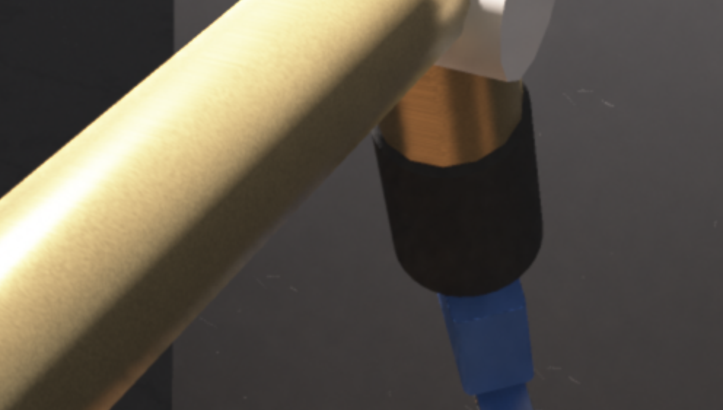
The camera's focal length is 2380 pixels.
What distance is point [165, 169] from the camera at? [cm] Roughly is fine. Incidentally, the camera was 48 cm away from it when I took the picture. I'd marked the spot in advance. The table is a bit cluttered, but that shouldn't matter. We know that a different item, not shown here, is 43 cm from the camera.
48
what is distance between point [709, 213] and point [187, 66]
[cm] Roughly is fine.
46
